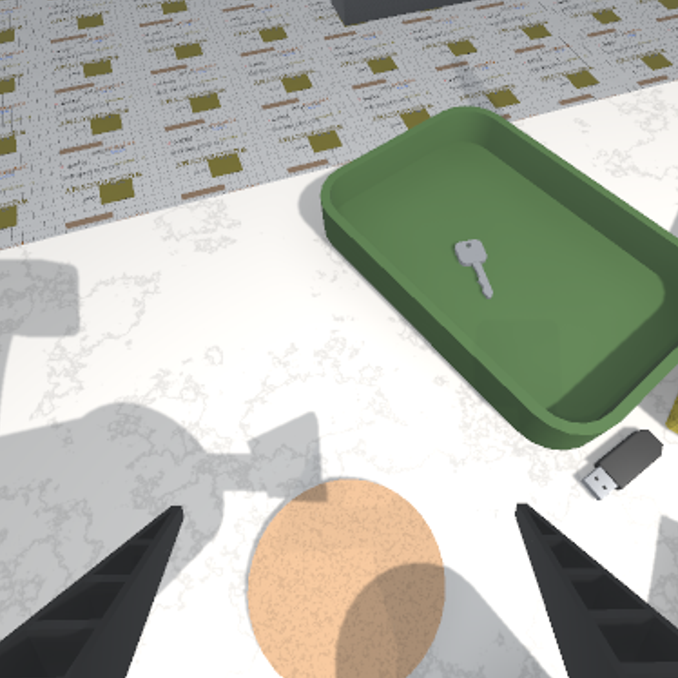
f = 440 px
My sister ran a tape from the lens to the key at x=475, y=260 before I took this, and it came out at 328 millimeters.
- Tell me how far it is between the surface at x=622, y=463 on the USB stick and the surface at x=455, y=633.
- 137 millimeters
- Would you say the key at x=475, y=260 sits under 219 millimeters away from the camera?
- no
